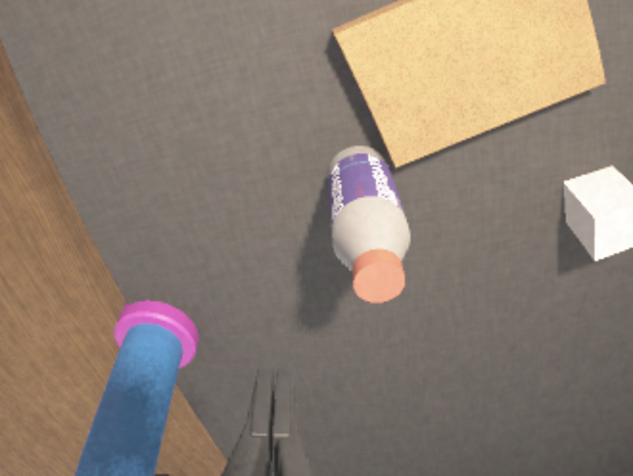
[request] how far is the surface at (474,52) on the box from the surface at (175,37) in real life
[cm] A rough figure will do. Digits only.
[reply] 22
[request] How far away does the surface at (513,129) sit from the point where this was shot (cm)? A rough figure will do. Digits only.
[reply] 37
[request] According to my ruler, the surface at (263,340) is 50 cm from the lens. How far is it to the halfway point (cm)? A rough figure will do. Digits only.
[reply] 25
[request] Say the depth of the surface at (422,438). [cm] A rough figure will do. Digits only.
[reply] 62
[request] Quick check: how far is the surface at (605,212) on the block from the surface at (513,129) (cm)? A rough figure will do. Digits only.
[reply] 10
